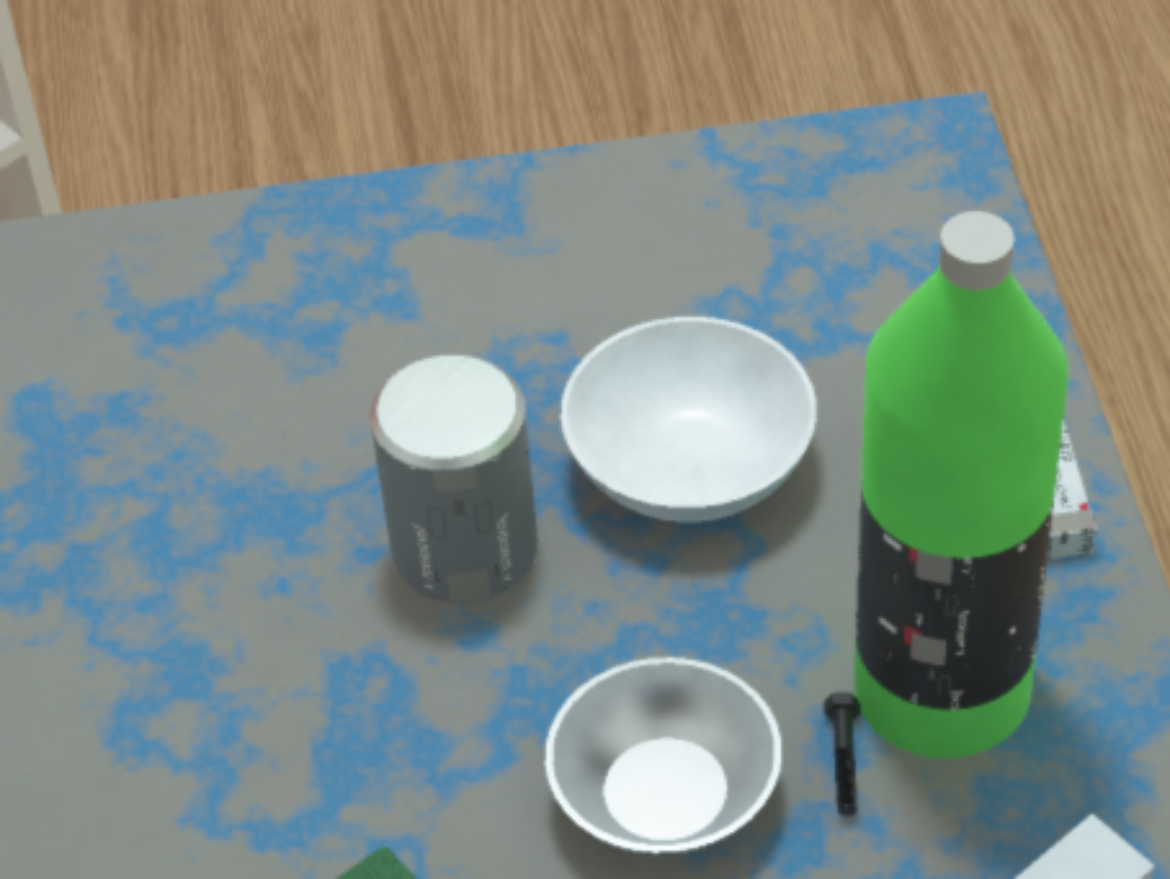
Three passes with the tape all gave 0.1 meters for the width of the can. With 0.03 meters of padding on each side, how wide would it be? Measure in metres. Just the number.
0.16
